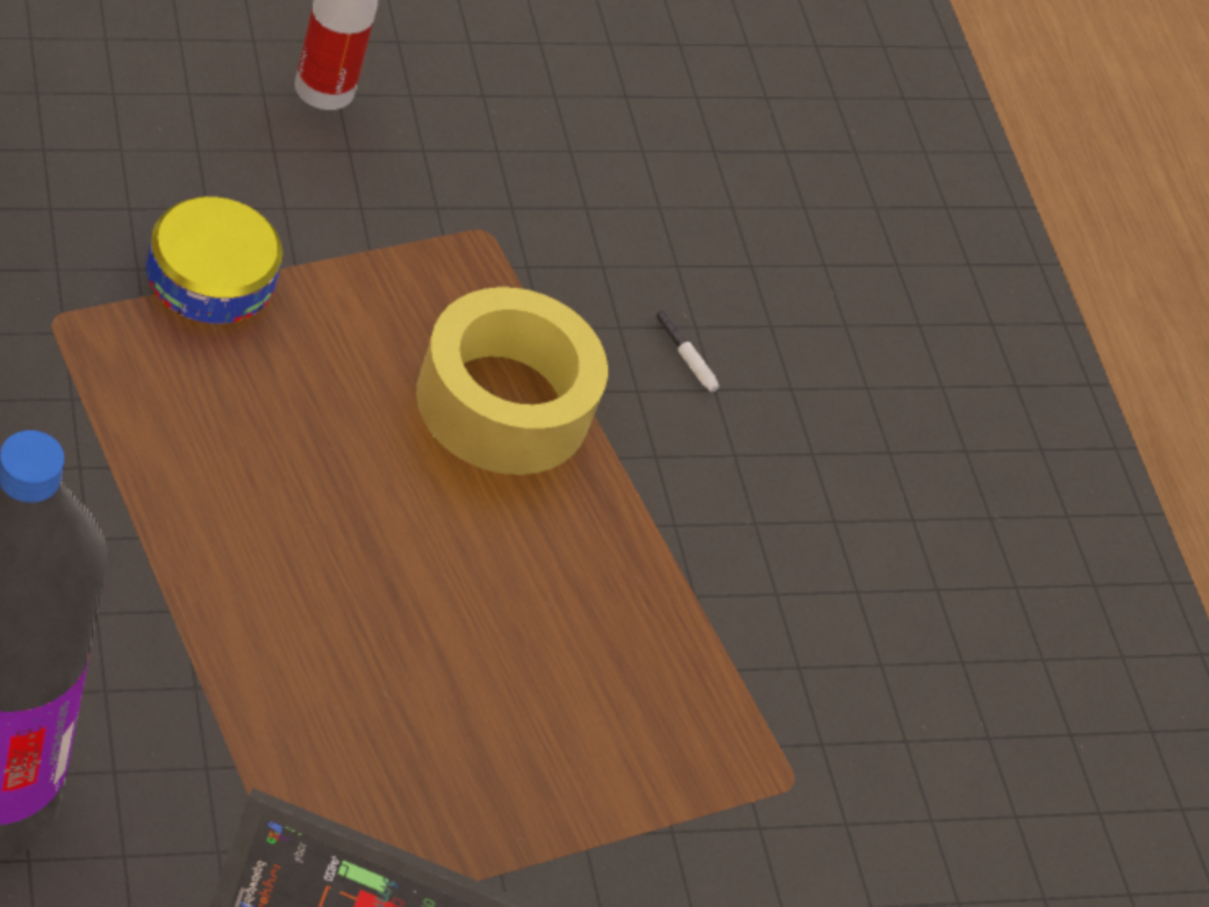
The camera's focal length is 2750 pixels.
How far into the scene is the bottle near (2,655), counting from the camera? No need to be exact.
approximately 1.3 m
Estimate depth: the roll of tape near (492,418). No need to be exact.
approximately 1.7 m
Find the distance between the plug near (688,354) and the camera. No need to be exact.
approximately 1.8 m
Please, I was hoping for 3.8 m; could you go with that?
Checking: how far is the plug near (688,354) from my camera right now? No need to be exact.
approximately 1.8 m
